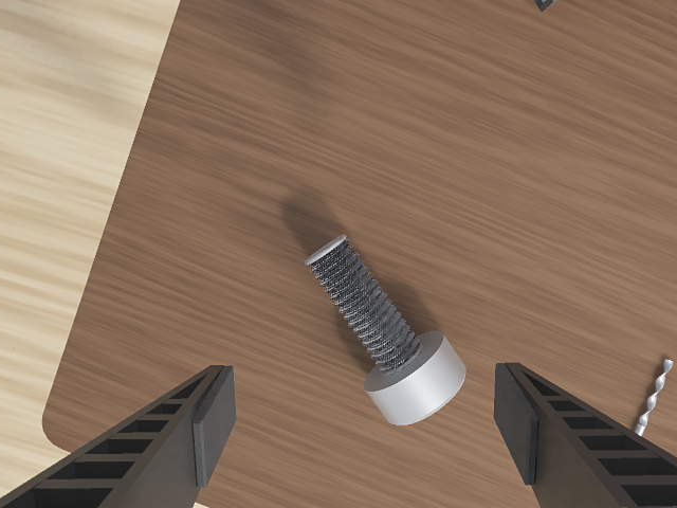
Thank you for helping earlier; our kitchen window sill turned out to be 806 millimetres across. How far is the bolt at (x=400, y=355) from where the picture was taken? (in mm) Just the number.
219
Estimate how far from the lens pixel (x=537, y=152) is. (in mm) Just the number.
229
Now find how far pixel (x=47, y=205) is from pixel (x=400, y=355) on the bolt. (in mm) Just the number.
160
